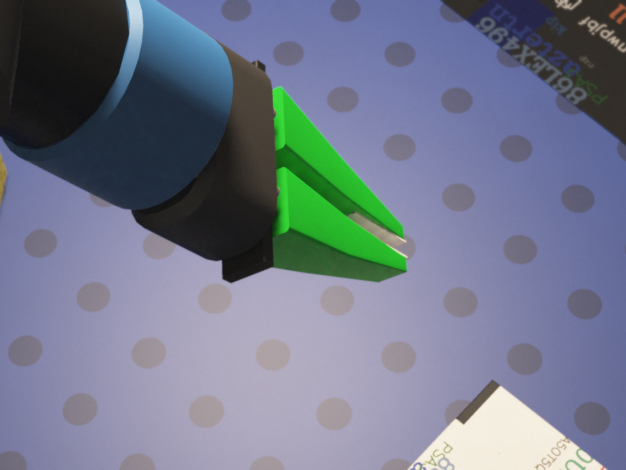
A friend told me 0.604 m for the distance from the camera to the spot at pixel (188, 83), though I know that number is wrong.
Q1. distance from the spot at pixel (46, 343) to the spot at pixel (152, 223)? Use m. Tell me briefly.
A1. Estimated: 0.385 m.

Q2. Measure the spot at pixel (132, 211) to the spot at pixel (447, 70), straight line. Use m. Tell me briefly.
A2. My estimate is 0.483 m.

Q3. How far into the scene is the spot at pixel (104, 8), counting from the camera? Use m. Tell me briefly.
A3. Roughly 0.486 m from the viewpoint.

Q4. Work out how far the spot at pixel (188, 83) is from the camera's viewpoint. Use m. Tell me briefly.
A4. Close to 0.507 m.

